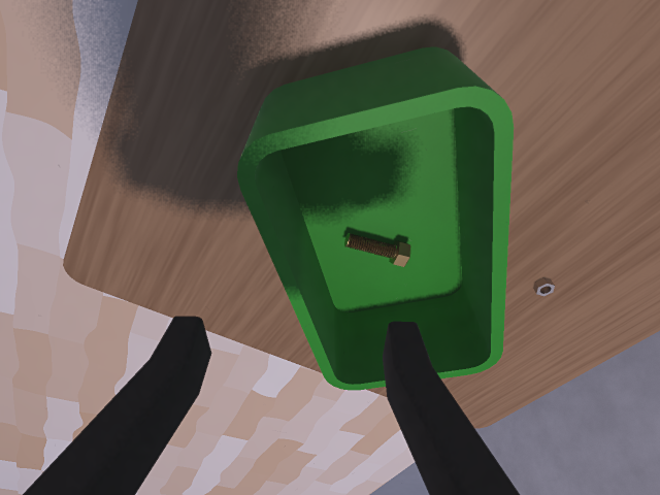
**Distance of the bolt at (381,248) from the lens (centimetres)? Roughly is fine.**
About 21 cm.

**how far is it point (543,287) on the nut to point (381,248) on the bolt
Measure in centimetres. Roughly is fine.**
About 11 cm.

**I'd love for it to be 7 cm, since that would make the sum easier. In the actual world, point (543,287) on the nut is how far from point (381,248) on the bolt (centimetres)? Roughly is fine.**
About 11 cm.

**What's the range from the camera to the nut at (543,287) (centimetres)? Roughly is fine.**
About 24 cm.

